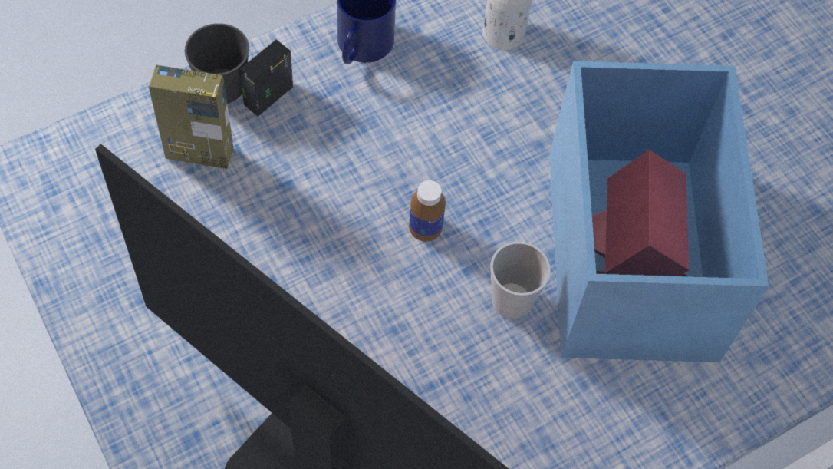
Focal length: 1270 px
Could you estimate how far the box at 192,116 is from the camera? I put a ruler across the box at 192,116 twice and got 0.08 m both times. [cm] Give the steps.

True size ≈ 8.0 cm, as given
Edge pixels: (157, 121), (228, 111)
Size in pixels = sqrt((228 - 157)^2 + (121 - 111)^2) = 72 px
Depth = focal length * true size / size in pixels = 1270 * 8.0 / 72 = 141.1 cm
